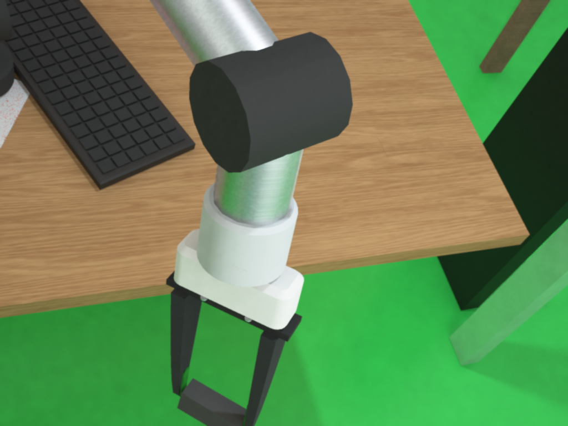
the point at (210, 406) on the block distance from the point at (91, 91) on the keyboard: 47.5 centimeters.
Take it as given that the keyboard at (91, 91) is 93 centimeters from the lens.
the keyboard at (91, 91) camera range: 93 centimeters.
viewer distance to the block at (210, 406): 59.2 centimeters.
